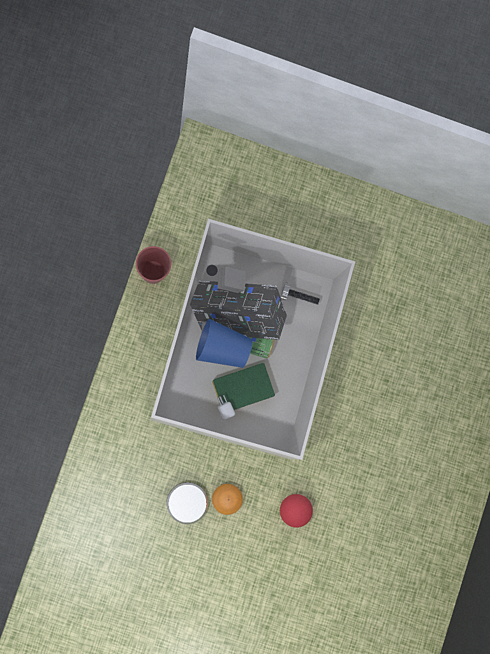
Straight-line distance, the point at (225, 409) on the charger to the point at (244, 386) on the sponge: 0.07m.
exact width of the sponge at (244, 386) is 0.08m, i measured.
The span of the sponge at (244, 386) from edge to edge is 0.08m.
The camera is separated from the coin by 2.62m.
